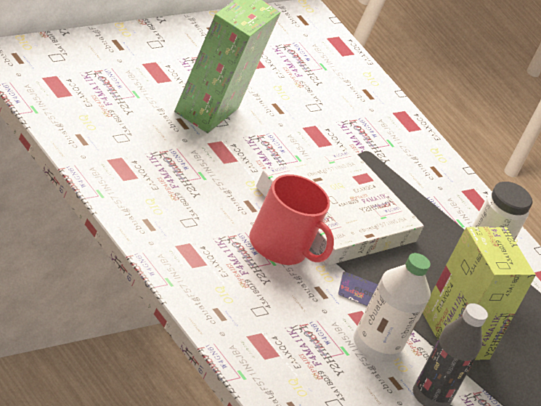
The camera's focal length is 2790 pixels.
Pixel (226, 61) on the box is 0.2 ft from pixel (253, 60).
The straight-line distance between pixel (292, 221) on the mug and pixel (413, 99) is 5.2 ft.
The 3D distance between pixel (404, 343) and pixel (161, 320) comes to 0.9 ft.
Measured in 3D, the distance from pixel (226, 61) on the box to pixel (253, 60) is 0.2 ft.
